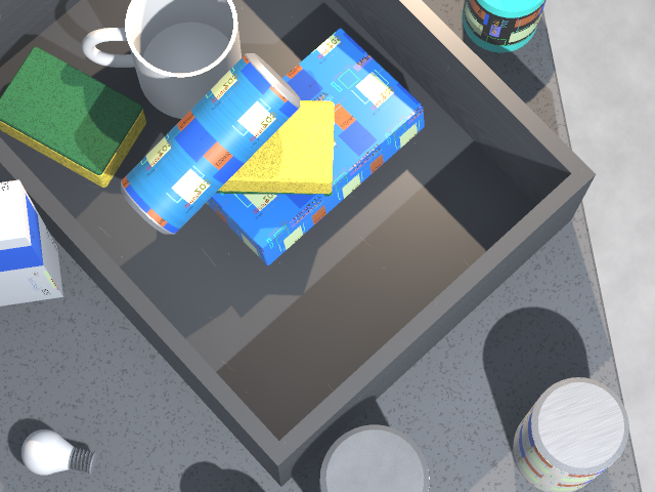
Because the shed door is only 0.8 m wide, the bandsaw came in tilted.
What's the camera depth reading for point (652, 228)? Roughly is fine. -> approximately 2.2 m
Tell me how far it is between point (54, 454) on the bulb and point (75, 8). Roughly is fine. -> approximately 0.4 m
